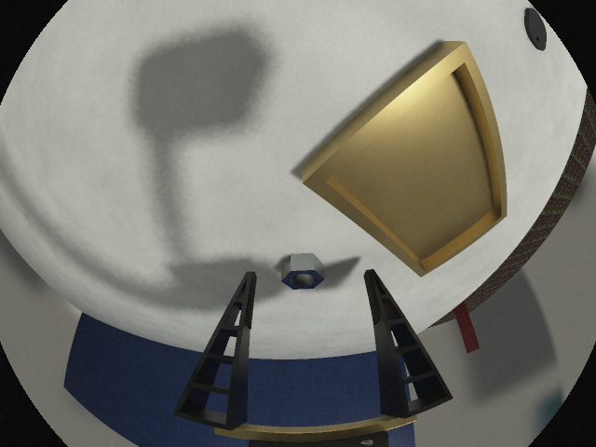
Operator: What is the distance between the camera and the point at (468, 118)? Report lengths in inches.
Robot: approximately 2.4 in
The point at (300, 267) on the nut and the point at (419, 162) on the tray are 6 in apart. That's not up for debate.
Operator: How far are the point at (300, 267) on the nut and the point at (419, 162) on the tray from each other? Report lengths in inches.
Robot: 6 in
